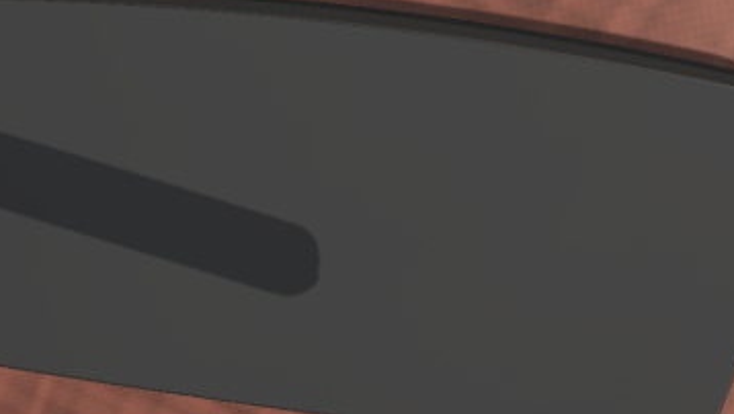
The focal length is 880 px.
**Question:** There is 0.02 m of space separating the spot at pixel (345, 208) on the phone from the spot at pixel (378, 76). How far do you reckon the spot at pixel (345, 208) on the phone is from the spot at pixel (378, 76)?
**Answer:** 0.02 m

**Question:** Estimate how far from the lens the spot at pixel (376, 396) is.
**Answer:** 0.139 m

